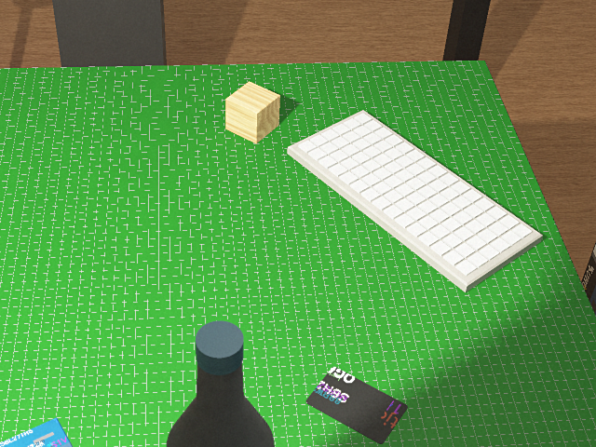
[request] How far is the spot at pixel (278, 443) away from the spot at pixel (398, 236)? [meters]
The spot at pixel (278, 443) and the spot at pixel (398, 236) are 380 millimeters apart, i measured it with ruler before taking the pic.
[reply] 0.38
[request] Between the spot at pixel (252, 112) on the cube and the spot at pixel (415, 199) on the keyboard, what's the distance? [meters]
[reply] 0.285
